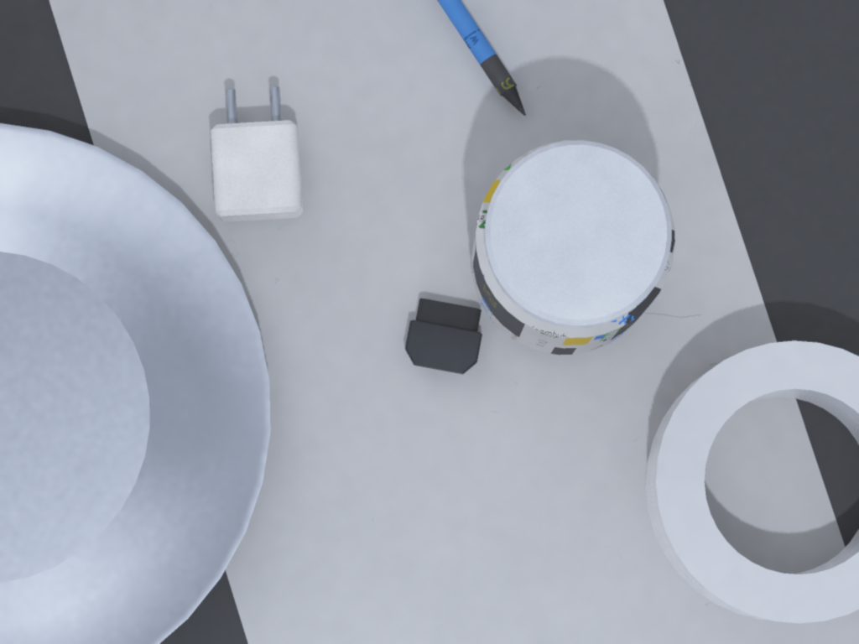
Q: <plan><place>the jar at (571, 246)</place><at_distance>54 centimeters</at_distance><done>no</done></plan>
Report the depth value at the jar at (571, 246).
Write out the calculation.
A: Physical size: about 7.9 cm
Opposite edges: (492, 184), (647, 308)
Size in the image = sqrt((647 - 492)^2 + (308 - 184)^2) = 198 px
Focal length: about 2620 px
Depth = focal length * physical size / size in the image = 2620 * 7.9 / 198 = 104.5 cm
